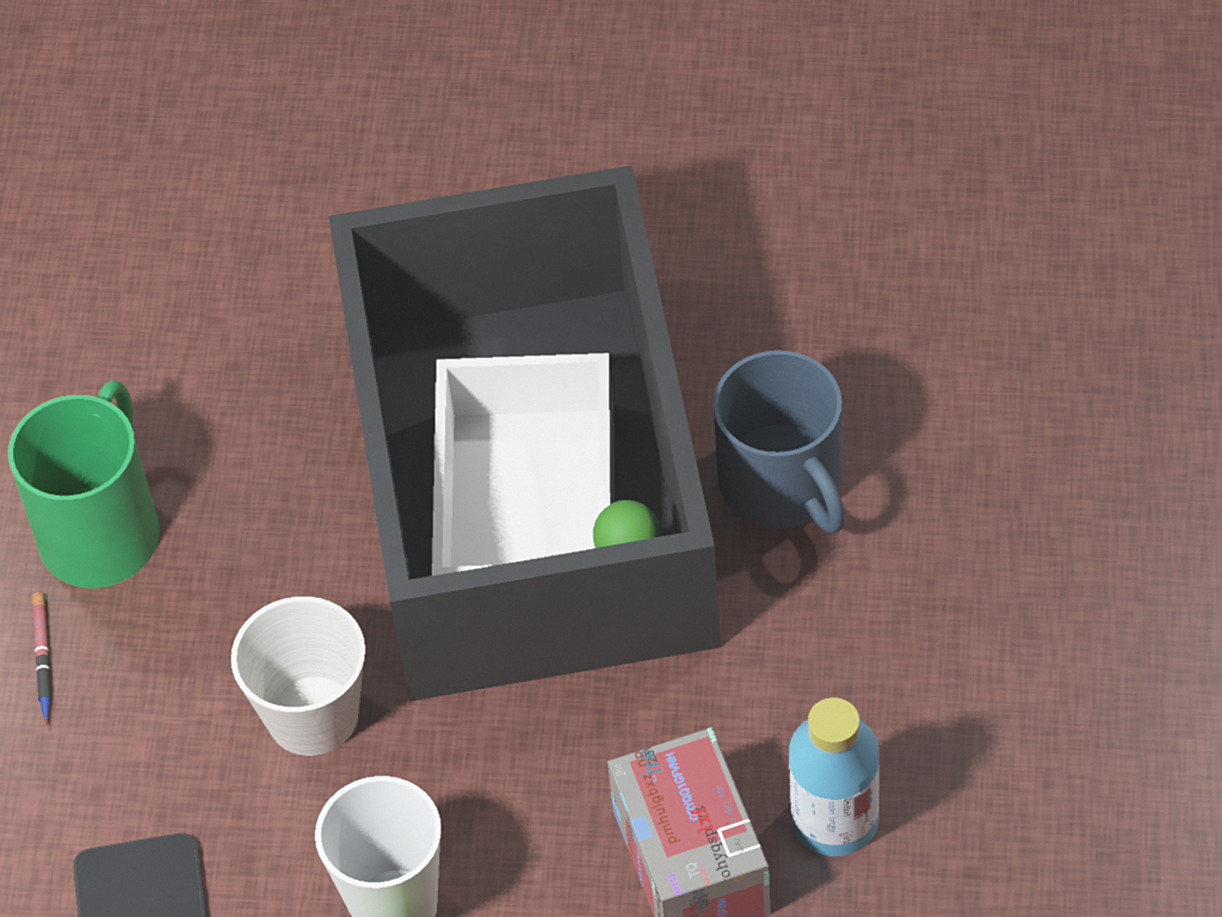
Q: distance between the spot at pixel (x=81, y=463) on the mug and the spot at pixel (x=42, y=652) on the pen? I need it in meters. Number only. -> 0.13
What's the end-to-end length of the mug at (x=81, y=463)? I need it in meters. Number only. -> 0.13
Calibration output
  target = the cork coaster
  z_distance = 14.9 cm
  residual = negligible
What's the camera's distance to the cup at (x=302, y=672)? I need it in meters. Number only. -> 2.44
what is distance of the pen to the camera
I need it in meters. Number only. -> 2.46
